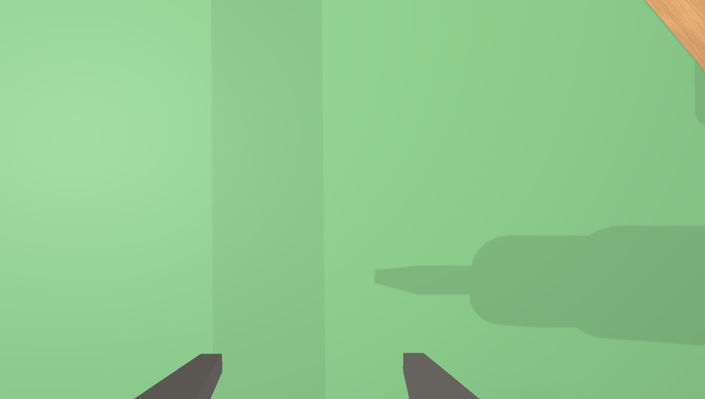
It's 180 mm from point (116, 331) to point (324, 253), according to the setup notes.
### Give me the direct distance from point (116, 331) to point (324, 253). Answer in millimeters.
180 mm.

